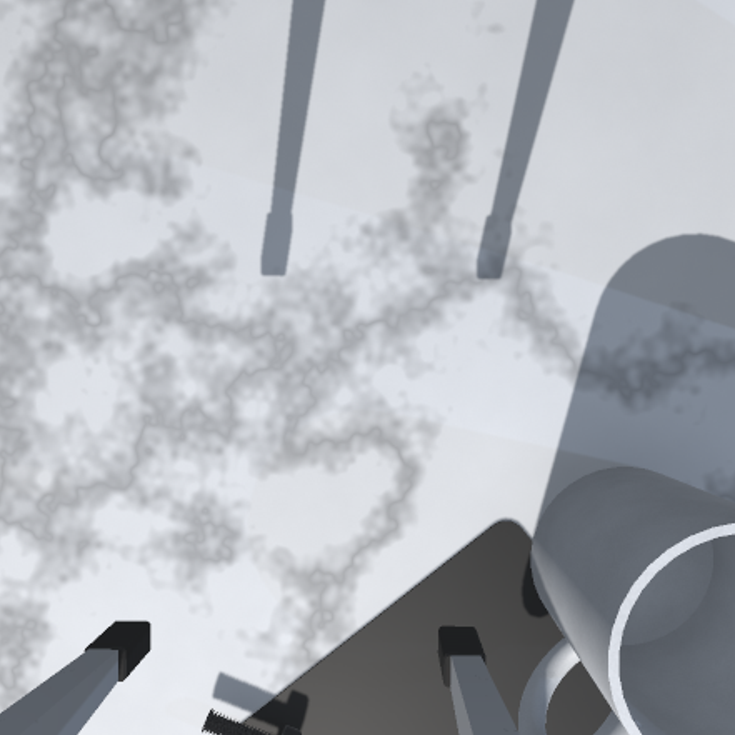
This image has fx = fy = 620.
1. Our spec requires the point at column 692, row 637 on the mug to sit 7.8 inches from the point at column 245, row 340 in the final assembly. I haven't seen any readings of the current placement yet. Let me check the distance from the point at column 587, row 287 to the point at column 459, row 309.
2.2 inches
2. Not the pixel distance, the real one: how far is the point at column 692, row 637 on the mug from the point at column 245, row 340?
8.7 inches
